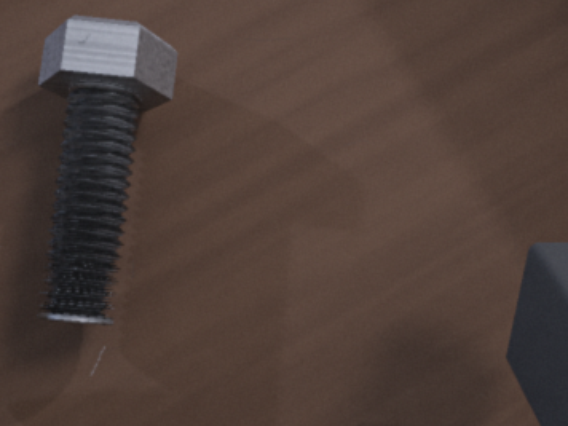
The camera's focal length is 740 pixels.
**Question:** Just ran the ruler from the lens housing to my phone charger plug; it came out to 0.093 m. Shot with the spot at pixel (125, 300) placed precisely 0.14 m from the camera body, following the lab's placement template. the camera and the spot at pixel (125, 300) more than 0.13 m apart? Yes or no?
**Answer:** yes

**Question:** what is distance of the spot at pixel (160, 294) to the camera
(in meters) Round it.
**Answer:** approximately 0.14 m

